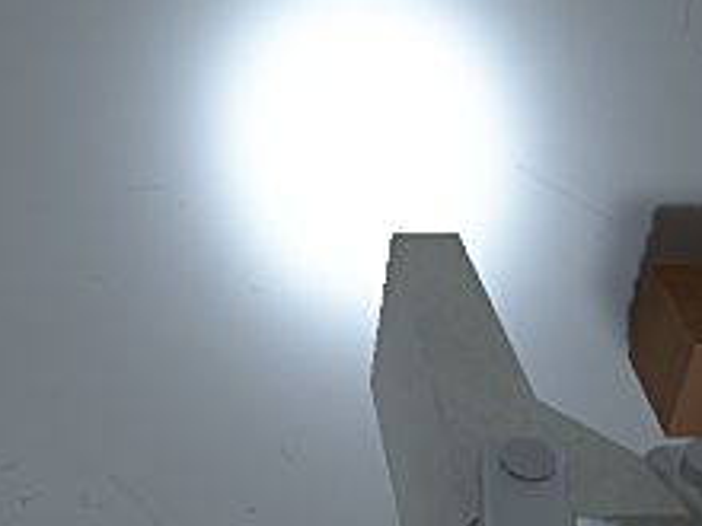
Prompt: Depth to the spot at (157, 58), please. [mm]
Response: Estimated at 265 mm.

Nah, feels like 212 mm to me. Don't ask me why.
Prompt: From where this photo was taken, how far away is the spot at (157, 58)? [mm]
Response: About 265 mm from the camera.

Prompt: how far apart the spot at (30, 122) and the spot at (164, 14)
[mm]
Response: That's roughly 37 mm.

